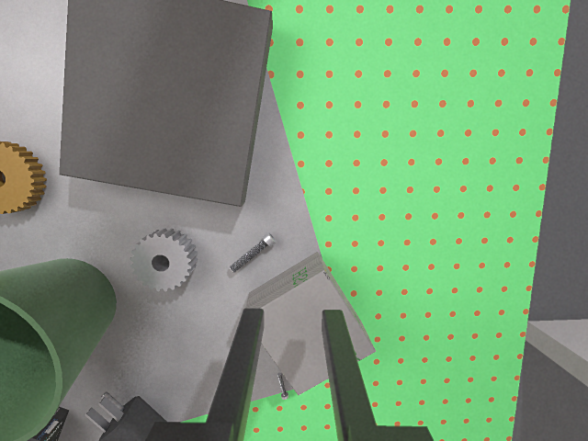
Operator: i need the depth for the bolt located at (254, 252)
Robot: 21.9 centimetres
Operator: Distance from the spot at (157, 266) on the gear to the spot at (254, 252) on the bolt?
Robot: 6.4 centimetres
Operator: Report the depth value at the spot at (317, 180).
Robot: 22 centimetres
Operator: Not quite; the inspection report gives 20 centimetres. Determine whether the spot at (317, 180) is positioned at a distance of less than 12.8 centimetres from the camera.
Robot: no
